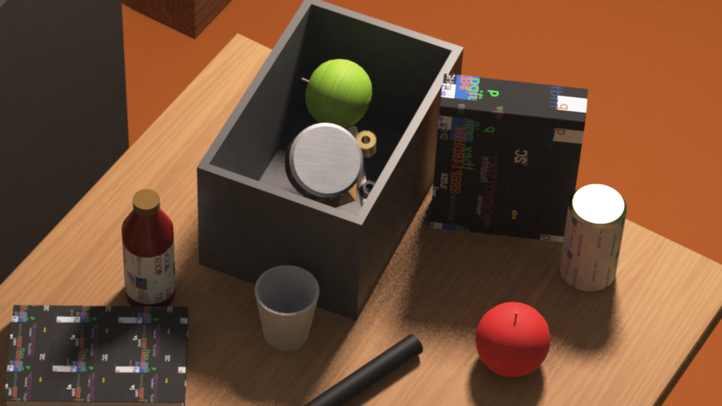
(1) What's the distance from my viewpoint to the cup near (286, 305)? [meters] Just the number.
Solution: 2.93
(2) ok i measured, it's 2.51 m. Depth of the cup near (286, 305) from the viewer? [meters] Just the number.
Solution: 2.51
